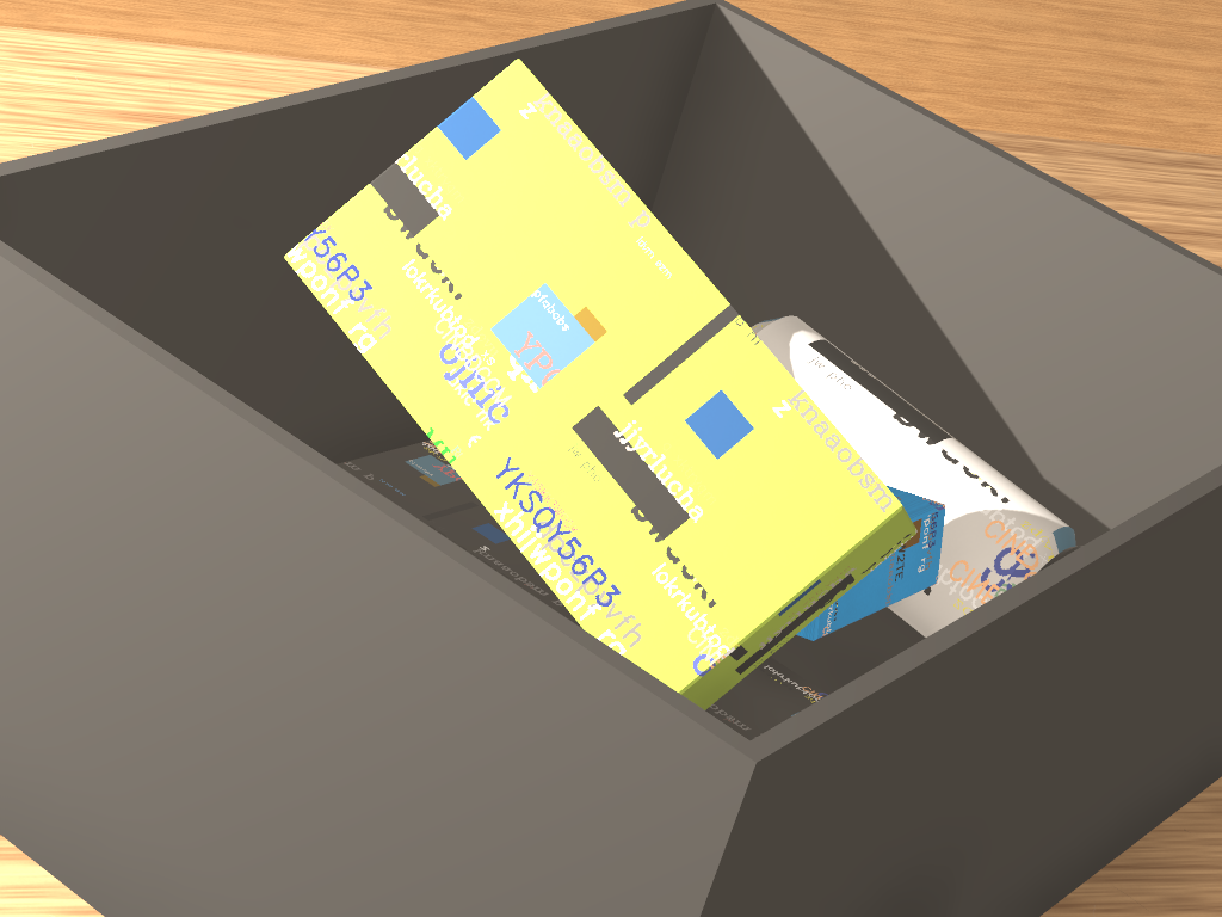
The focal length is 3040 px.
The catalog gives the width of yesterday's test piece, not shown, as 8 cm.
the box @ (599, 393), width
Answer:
Roughly 9 cm
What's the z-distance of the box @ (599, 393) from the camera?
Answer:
Roughly 88 cm
